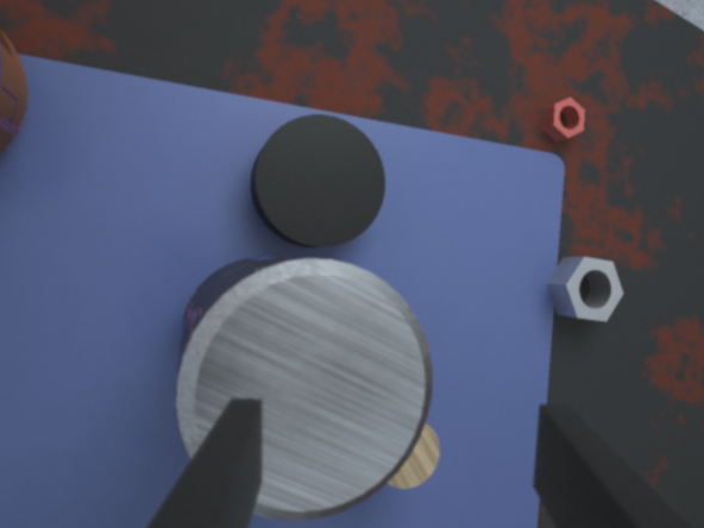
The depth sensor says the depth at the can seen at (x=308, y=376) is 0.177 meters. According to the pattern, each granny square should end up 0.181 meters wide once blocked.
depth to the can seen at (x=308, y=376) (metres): 0.177
